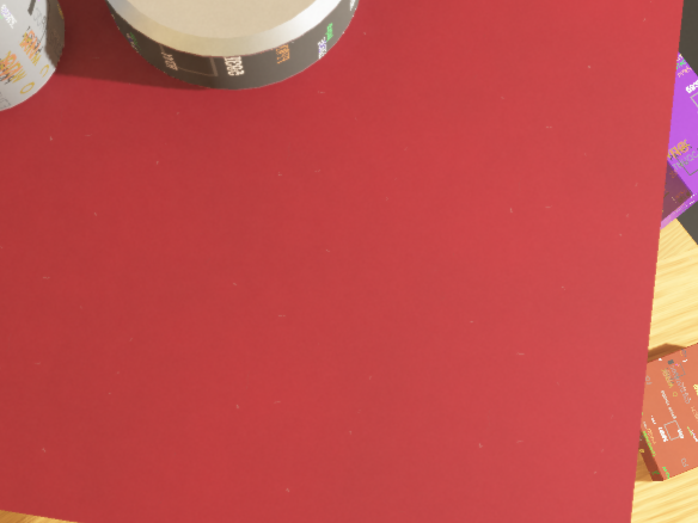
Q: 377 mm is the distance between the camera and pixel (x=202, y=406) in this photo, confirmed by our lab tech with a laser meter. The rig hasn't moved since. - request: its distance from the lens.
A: 377 mm
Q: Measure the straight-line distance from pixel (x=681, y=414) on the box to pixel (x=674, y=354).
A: 55 mm
